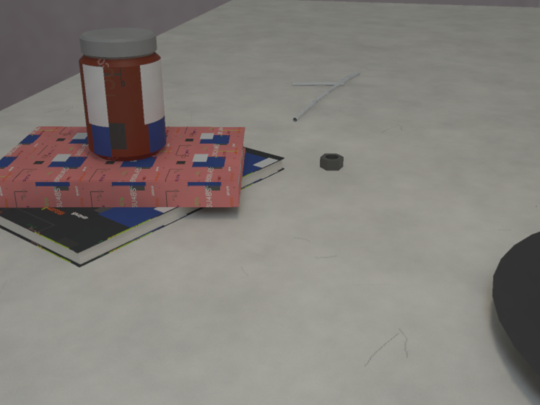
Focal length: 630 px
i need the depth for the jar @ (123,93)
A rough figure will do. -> 0.48 m
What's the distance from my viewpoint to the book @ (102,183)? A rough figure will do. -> 0.48 m
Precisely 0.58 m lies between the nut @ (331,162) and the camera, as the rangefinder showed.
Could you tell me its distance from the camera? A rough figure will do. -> 0.58 m
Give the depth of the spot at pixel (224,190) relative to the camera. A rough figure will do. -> 0.48 m
